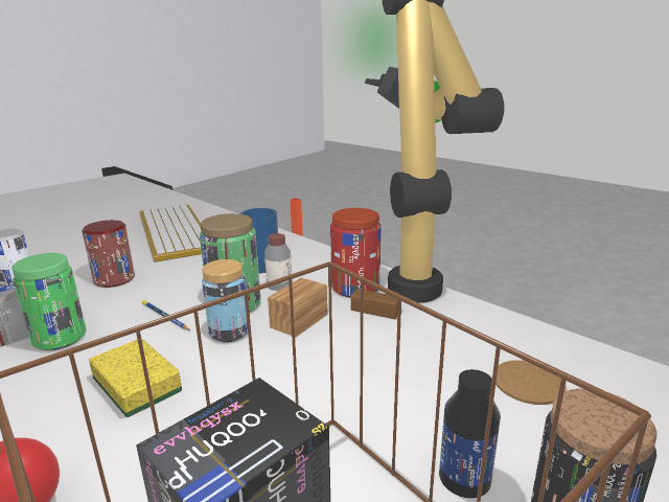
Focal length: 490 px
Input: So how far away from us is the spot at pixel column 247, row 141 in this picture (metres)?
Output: The depth of the spot at pixel column 247, row 141 is 5.094 m.
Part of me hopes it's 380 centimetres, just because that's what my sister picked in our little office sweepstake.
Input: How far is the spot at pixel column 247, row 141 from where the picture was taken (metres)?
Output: The spot at pixel column 247, row 141 is at a depth of 5.094 m.
